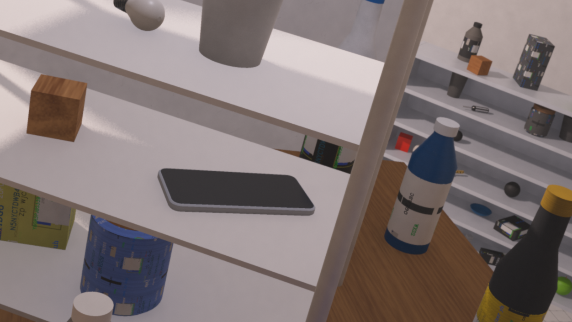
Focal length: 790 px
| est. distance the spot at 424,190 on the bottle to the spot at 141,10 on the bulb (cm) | 45.1 |
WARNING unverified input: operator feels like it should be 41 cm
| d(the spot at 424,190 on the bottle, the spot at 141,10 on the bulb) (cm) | 45.1 |
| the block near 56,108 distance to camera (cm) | 77 |
